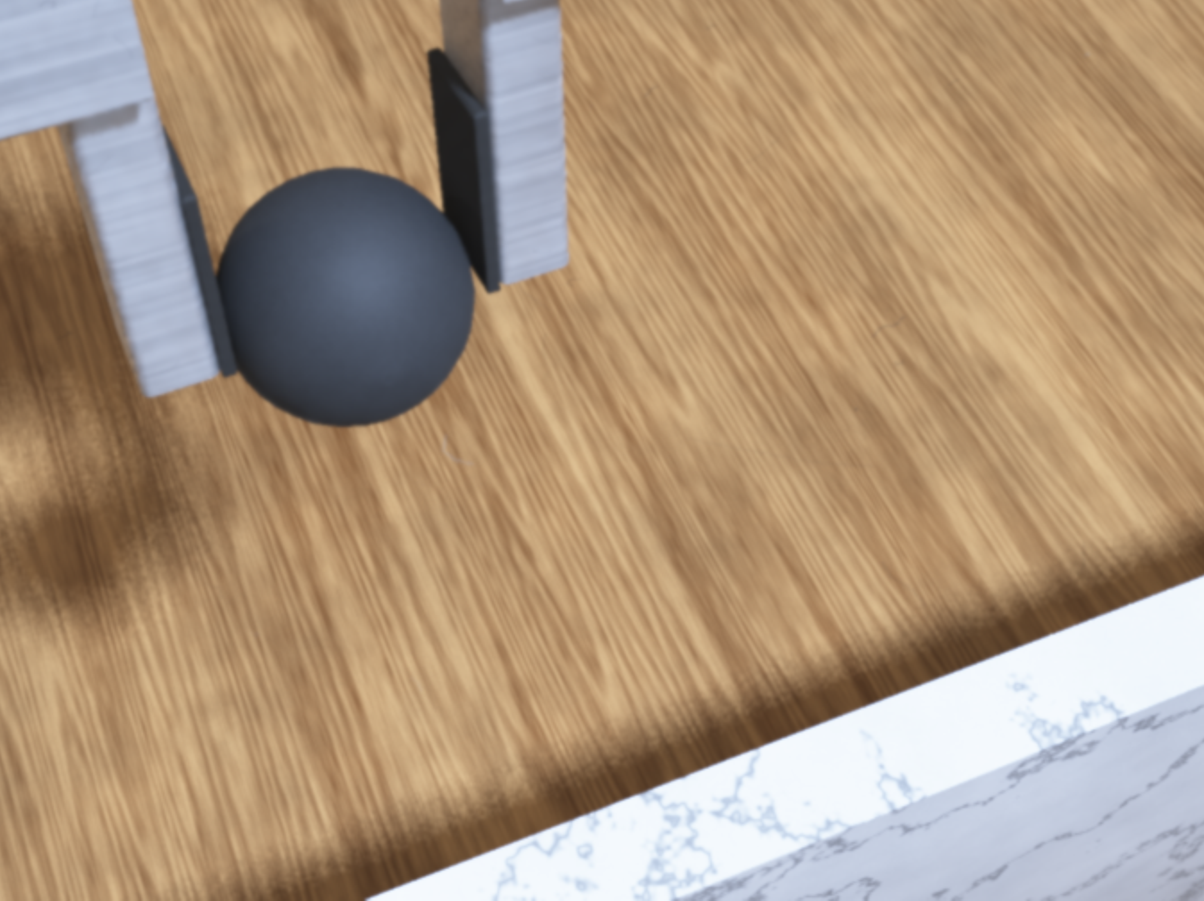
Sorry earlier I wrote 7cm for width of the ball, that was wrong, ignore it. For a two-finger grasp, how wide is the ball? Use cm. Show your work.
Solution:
Distance from the camera ≈ 24.4 cm
Edges: (228, 323), (468, 268)
Apparent size = sqrt((468 - 228)^2 + (323 - 268)^2) = 246 px
Focal length ≈ 1660 px
Actual size = distance from the camera * apparent size / focal length = 24.4 * 246 / 1660 = 3.6 cm
